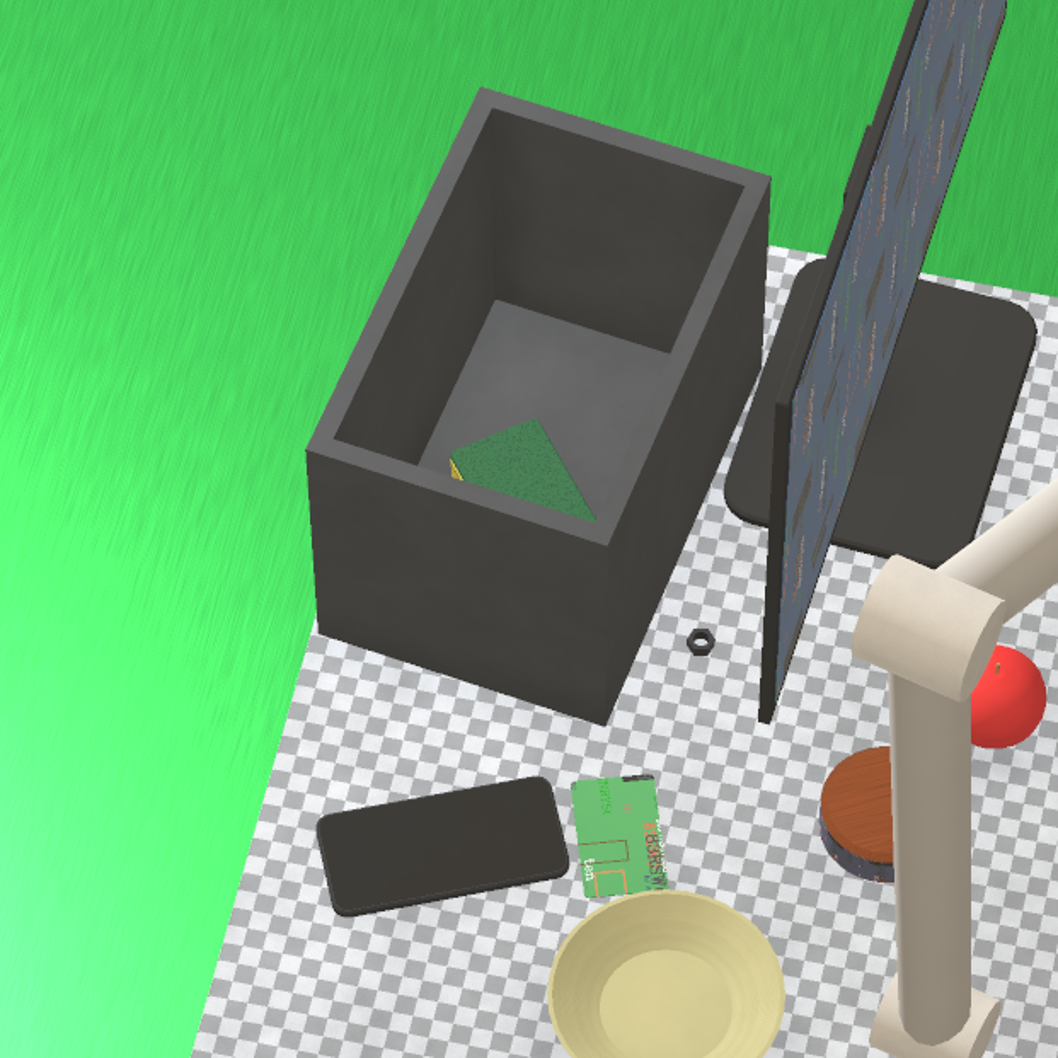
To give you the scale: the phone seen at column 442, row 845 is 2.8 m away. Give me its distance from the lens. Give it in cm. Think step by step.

Depth ≈ 280.0 cm, as given
No estimate is needed, so the answer is 280.0 cm.
